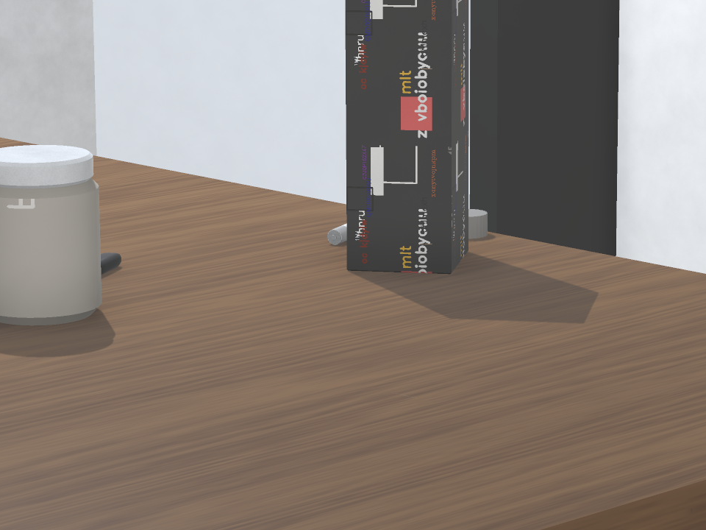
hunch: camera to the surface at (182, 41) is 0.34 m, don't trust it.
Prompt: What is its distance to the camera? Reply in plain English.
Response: The depth of the surface at (182, 41) is 5.54 m.

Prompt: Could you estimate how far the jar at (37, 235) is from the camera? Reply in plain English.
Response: The distance between the lens and the jar at (37, 235) is 1.62 m.

